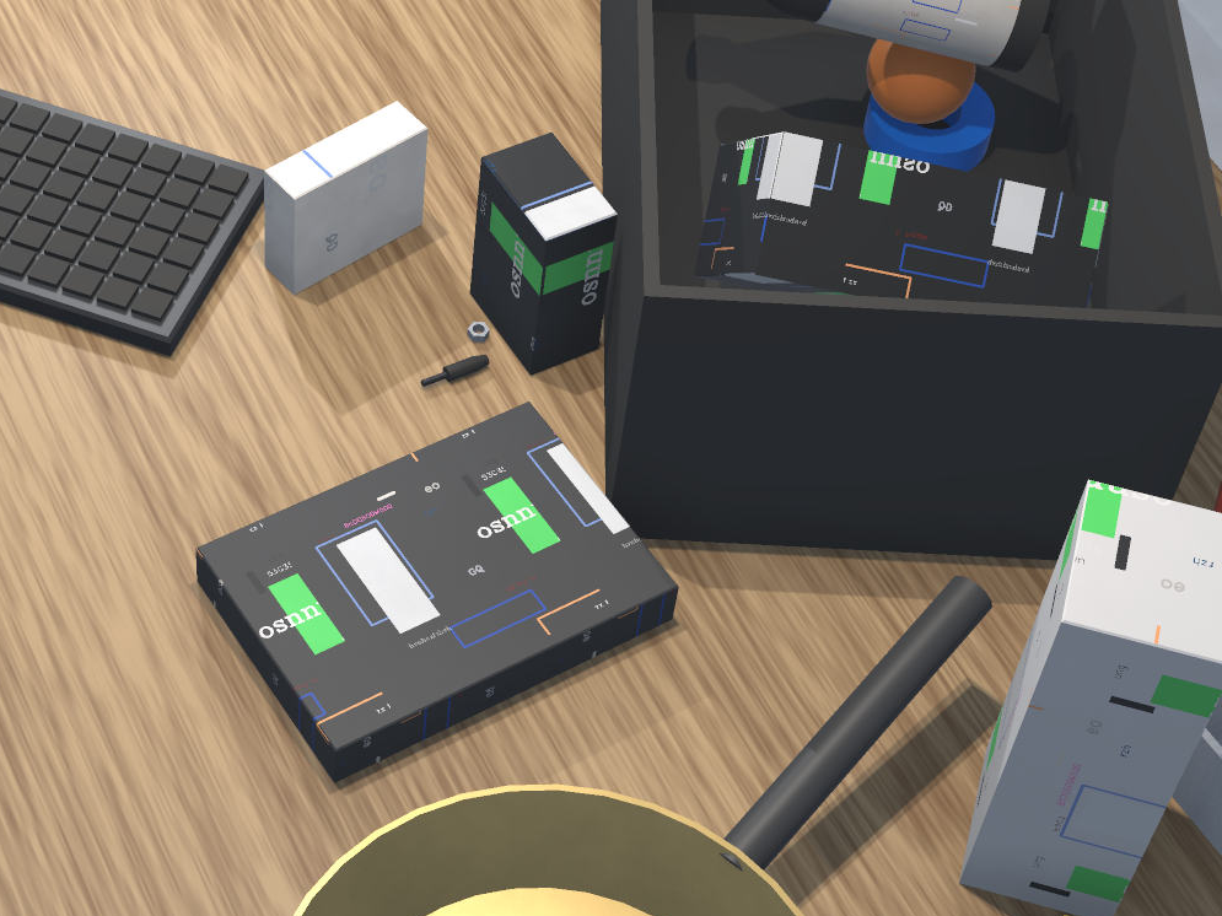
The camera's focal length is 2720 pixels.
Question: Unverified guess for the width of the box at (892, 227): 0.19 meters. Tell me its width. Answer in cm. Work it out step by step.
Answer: Distance ≈ 122.9 cm
Endpoints: (889, 296), (916, 162)
Size in pixels = sqrt((916 - 889)^2 + (296 - 162)^2) = 137 px
True size = distance * size in pixels / focal length = 122.9 * 137 / 2720 = 6.2 cm
